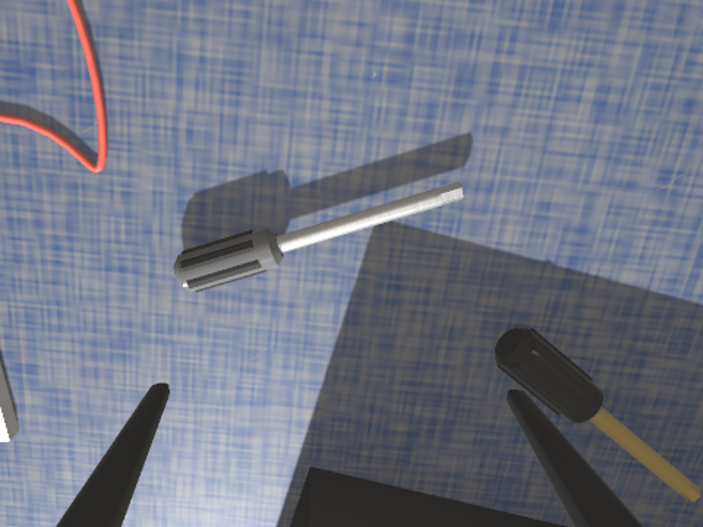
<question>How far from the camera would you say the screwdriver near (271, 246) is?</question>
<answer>Maybe 24.7 centimeters.</answer>
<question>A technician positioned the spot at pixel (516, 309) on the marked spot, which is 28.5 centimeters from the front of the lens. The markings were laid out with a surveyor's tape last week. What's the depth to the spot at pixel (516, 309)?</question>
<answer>The camera is 28.5 centimeters from the spot at pixel (516, 309).</answer>
